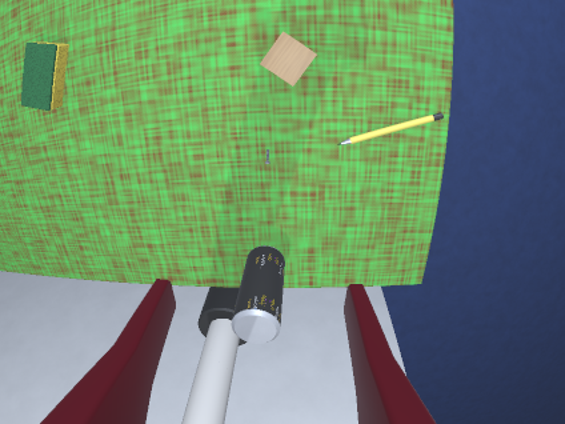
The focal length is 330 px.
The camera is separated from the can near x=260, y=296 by 34.6 centimeters.
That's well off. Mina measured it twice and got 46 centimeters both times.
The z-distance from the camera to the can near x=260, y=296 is 46 centimeters.
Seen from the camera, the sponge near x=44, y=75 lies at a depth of 42.2 centimeters.
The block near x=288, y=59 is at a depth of 40.3 centimeters.
